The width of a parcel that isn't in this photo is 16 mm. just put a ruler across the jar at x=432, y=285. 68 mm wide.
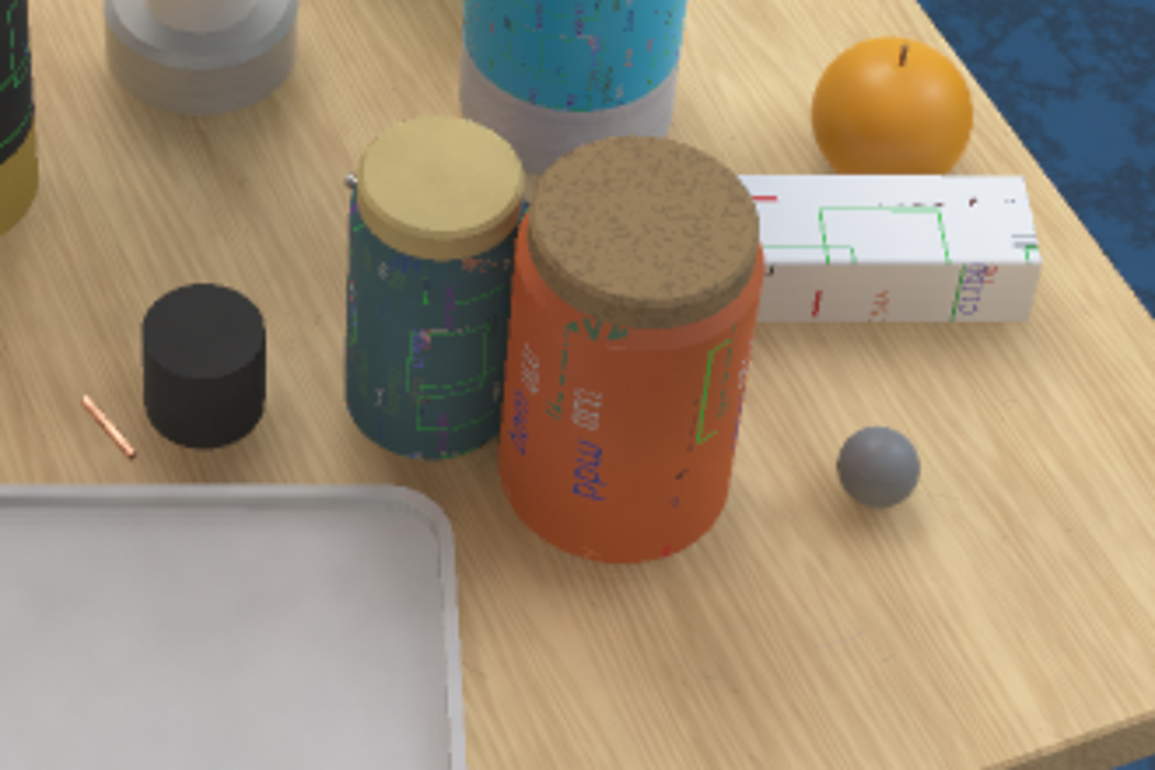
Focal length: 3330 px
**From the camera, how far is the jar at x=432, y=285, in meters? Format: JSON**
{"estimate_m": 1.394}

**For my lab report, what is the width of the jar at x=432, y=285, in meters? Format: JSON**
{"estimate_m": 0.068}

